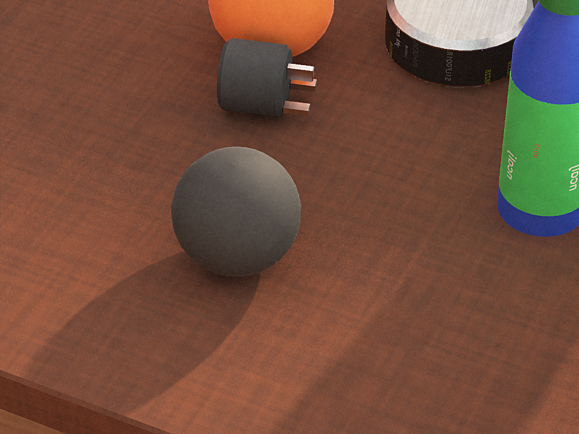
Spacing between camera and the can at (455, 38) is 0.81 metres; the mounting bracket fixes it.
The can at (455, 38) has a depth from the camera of 0.81 metres.
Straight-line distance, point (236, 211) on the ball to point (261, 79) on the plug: 0.096 metres.
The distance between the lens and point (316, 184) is 0.783 metres.
